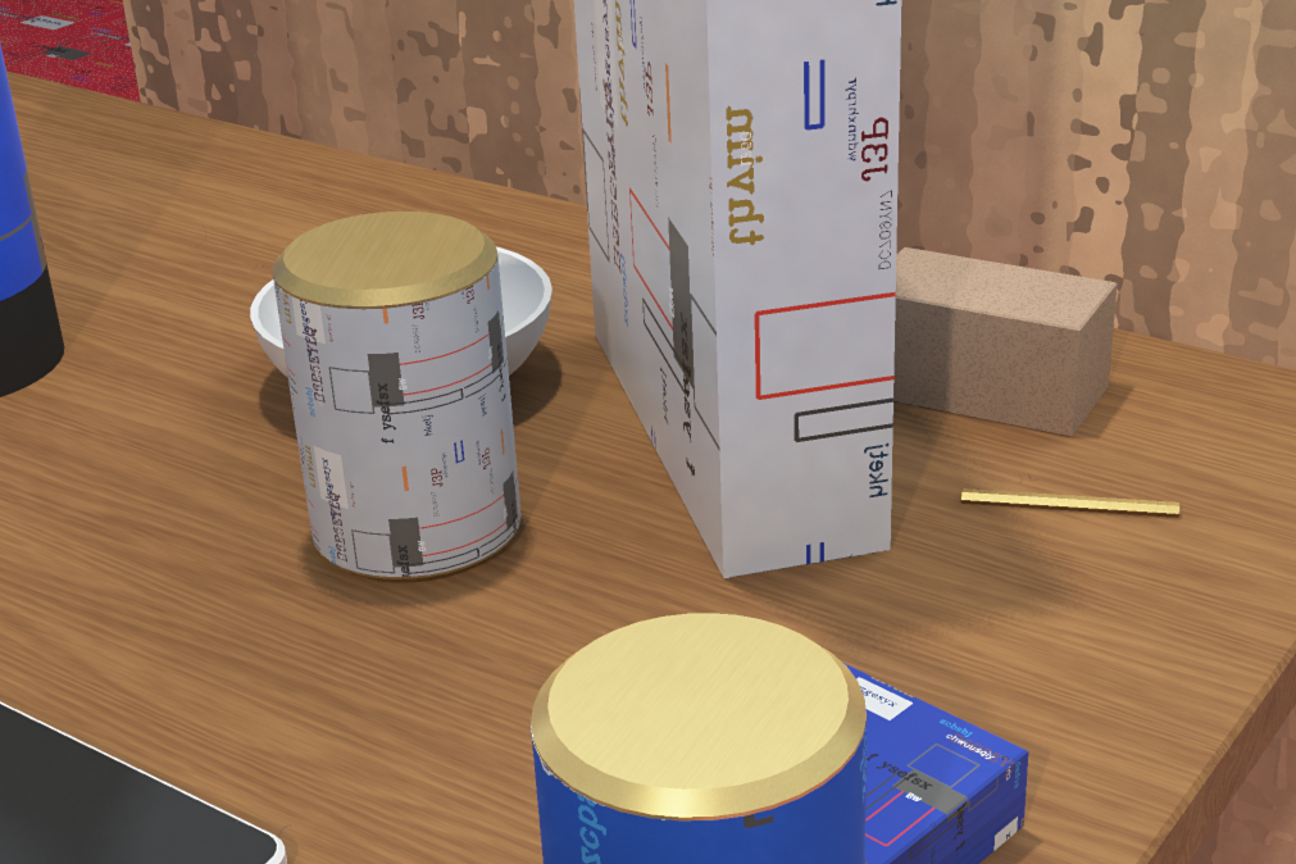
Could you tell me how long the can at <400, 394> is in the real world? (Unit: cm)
12.6
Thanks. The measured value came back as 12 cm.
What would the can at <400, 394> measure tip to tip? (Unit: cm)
12
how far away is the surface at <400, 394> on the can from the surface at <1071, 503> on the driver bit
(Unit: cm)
23.1
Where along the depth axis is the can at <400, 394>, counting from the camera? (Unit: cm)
61.7
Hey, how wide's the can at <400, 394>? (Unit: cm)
6.9
